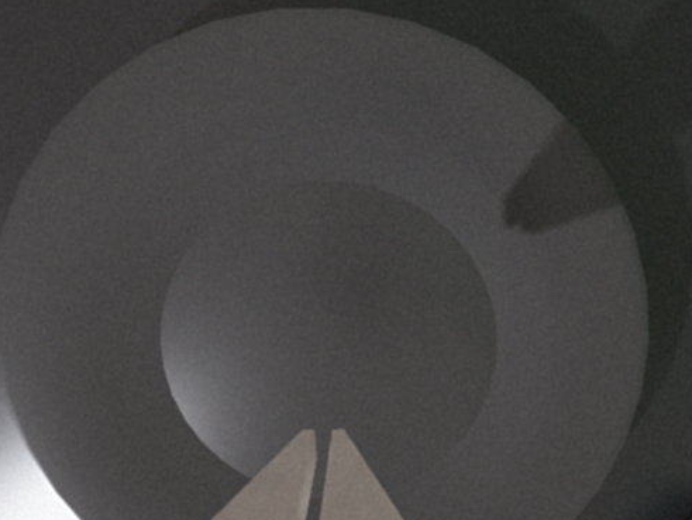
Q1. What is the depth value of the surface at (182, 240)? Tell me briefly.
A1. About 17.4 cm.

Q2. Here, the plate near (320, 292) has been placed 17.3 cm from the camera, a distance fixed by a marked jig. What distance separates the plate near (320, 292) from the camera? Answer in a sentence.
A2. It's 17.3 cm, as stated.

